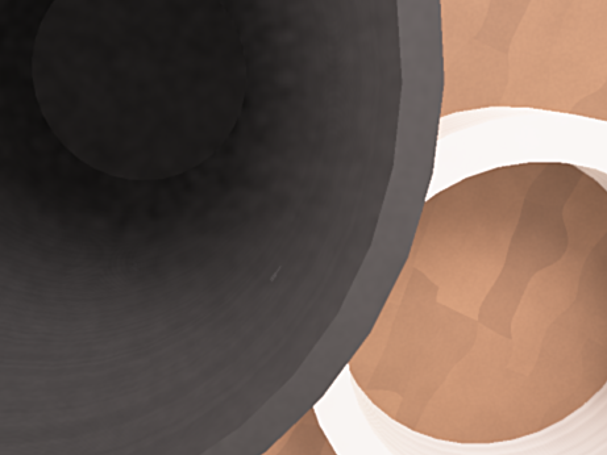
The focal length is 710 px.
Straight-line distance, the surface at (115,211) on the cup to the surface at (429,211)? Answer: Approximately 7.4 cm.
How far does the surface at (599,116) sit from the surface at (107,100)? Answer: It comes to 11.1 cm.
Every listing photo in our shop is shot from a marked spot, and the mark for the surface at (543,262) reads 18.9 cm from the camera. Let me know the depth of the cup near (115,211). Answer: That's 14.8 cm.
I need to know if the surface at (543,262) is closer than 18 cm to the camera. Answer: no
